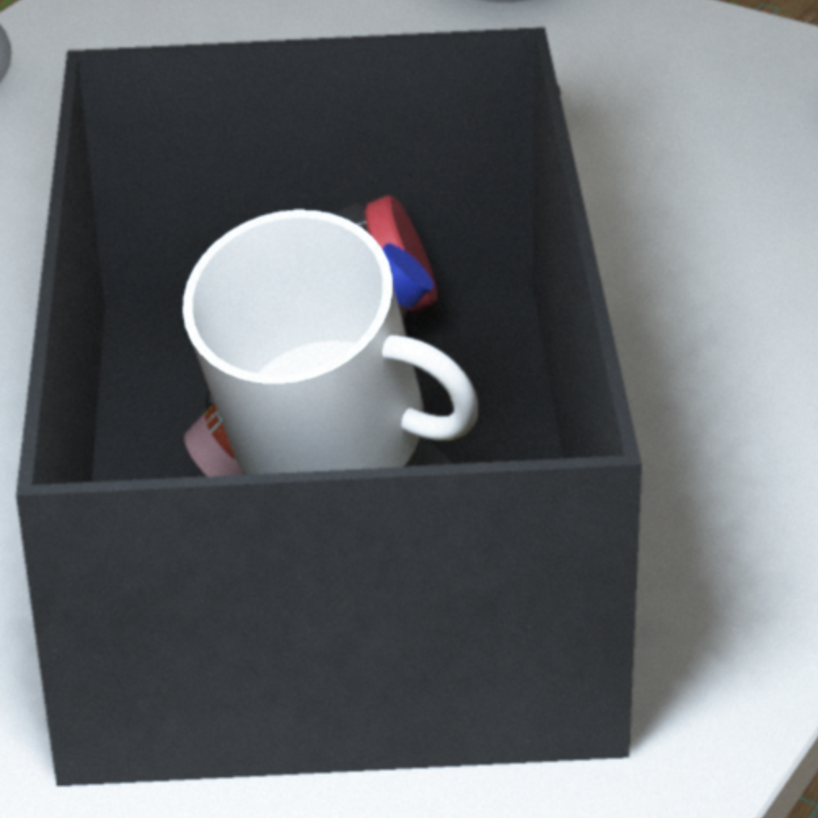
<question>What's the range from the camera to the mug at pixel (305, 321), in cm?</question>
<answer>112.4 centimeters</answer>
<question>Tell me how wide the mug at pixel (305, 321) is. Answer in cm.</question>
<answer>8.6 centimeters</answer>
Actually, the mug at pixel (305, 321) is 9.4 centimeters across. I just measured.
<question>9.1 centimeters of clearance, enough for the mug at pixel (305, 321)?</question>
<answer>no</answer>
